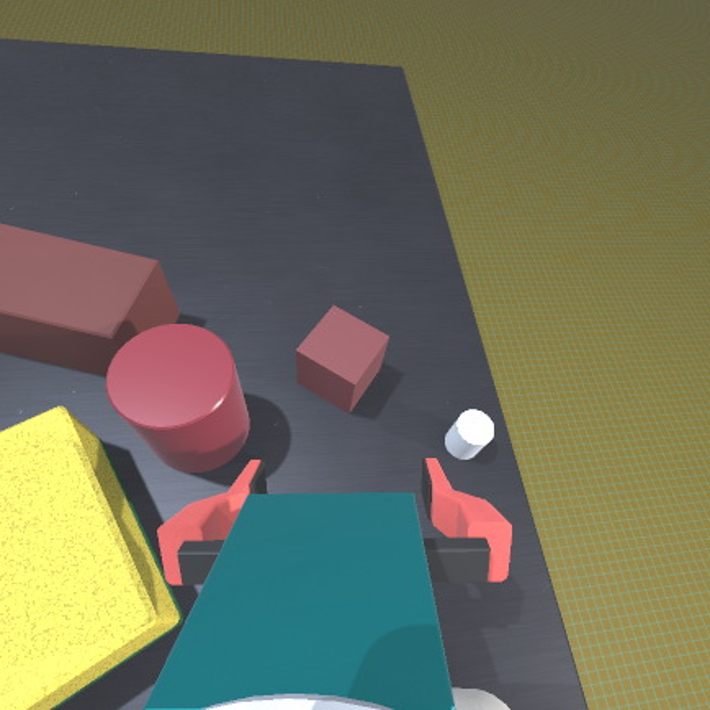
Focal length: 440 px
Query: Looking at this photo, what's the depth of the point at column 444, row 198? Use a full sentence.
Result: The camera sees the point at column 444, row 198 at a depth of 143.1cm.
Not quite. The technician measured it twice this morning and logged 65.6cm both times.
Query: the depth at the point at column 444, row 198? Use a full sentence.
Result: In camera coordinates, the point at column 444, row 198 has a depth of 65.6cm.
